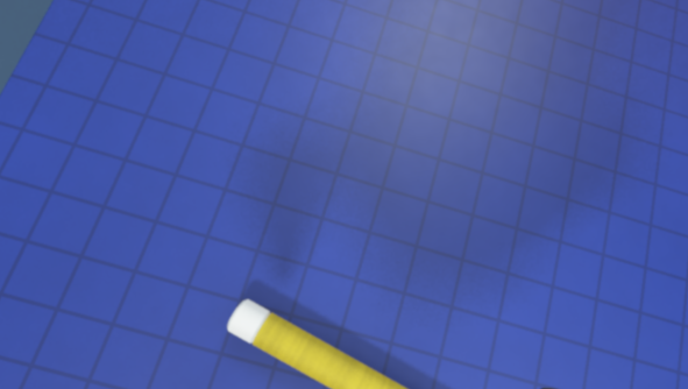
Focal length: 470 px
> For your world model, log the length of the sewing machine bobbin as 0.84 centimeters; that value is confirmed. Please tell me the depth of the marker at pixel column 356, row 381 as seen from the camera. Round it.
It's about 16 centimeters away.
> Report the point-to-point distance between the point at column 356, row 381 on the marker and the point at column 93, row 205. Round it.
12 centimeters
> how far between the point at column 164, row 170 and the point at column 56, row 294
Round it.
Around 6 centimeters.
